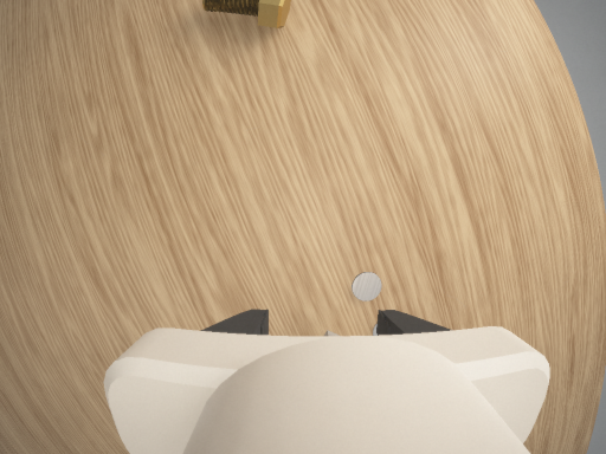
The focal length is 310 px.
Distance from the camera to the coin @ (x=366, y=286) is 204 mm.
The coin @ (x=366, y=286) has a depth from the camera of 204 mm.
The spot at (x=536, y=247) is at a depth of 205 mm.
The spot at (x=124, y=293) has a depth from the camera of 205 mm.
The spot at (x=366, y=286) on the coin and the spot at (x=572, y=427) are 375 mm apart.
